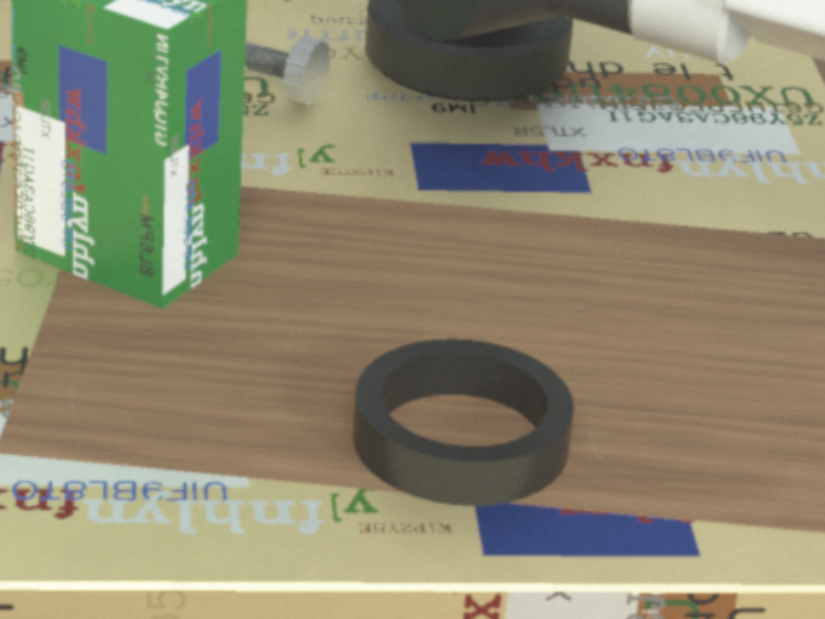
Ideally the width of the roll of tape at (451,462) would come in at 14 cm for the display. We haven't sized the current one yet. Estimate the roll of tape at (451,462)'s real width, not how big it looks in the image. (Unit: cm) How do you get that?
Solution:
Distance from the camera ≈ 112.9 cm
Edges: (353, 413), (571, 431)
Apparent span = sqrt((571 - 353)^2 + (431 - 413)^2) = 219 px
Focal length ≈ 2510 px
Actual span = distance from the camera * apparent span / focal length = 112.9 * 219 / 2510 = 9.9 cm
